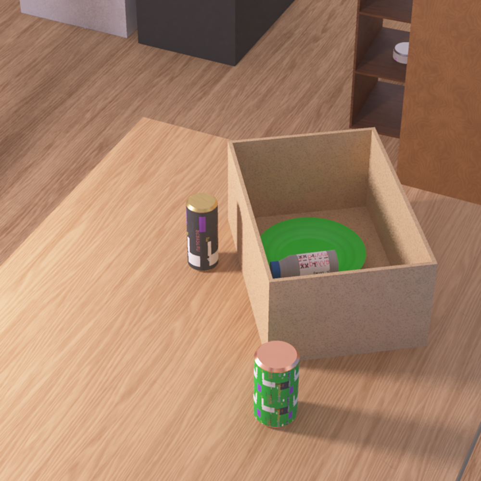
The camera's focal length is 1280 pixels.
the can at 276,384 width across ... 6 centimetres.
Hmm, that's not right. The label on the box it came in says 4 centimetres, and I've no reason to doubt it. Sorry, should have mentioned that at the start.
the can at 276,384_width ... 4 centimetres.
